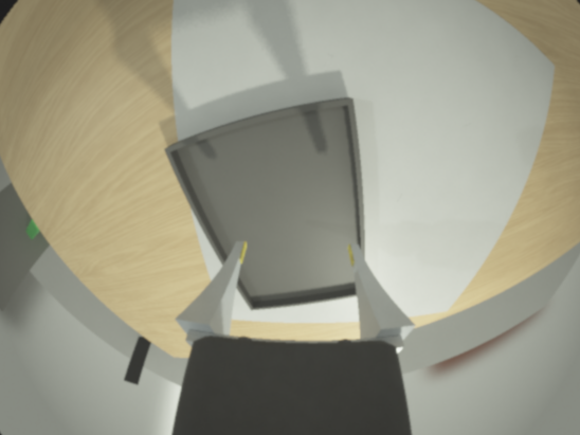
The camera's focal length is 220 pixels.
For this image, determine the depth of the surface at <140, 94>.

Approximately 115 mm.

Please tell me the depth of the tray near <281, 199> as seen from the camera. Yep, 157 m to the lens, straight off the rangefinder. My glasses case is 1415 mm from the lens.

Roughly 157 mm. The 157 m figure must have the wrong number or unit.

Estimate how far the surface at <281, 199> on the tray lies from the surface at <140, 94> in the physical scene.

Approximately 129 mm.

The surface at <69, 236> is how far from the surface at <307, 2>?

Approximately 341 mm.

